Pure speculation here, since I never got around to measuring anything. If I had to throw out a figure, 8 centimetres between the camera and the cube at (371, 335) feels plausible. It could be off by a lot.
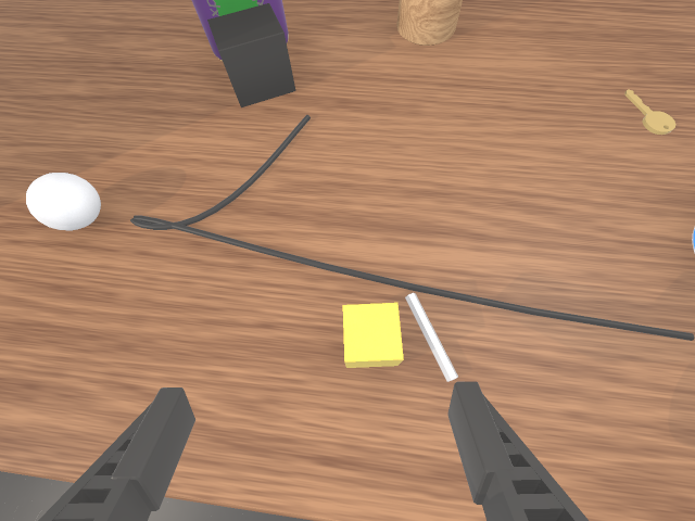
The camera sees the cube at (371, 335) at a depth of 18 centimetres.
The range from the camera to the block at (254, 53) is 26 centimetres.
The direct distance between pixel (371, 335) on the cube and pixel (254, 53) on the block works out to 23 centimetres.
